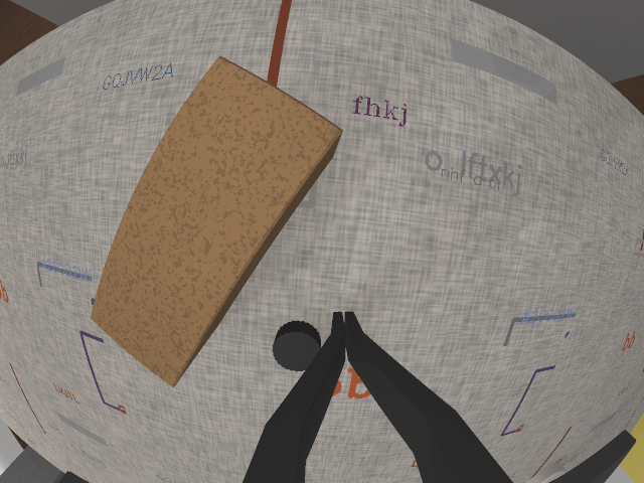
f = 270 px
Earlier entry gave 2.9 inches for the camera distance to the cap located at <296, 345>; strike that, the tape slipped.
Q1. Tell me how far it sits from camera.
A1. 5.1 inches

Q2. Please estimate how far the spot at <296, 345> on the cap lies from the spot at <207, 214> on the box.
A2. 3.3 inches

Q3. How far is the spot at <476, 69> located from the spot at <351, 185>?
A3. 4.1 inches

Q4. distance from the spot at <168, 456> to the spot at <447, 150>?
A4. 12.6 inches

